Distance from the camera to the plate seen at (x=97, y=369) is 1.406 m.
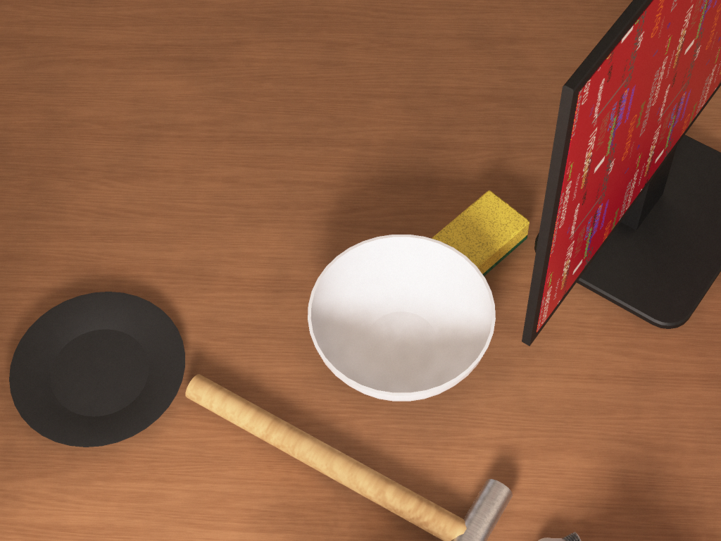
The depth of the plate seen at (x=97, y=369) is 1.406 m.
